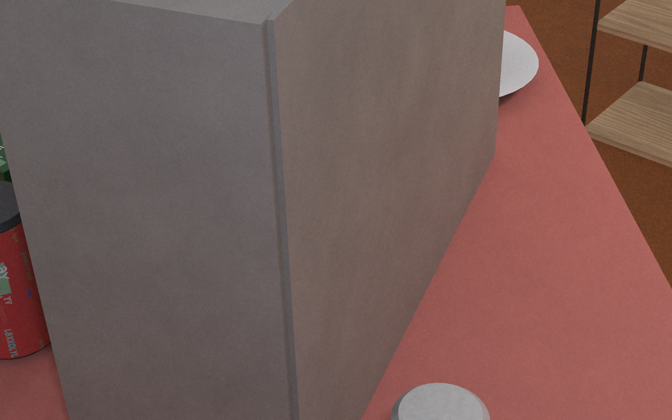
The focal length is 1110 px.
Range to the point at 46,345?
0.832 m
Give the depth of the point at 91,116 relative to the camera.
0.555 m
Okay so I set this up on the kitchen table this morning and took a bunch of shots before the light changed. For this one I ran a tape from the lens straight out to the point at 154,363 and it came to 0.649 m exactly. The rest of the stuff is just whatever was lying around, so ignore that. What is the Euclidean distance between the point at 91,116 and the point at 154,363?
0.166 m
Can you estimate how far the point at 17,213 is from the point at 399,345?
0.291 m
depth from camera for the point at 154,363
0.649 m
